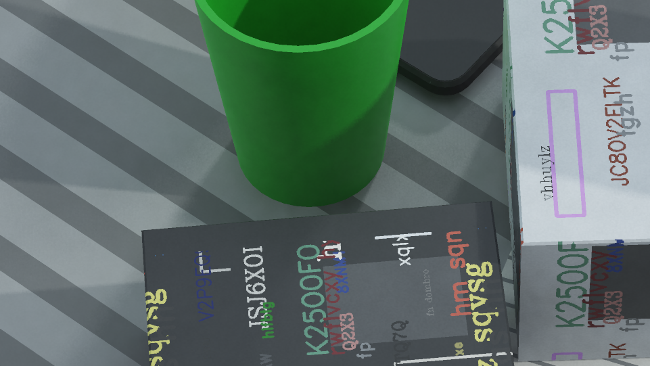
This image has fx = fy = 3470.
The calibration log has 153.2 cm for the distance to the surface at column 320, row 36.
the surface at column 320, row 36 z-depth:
153.2 cm
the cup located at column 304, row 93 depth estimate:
144.1 cm
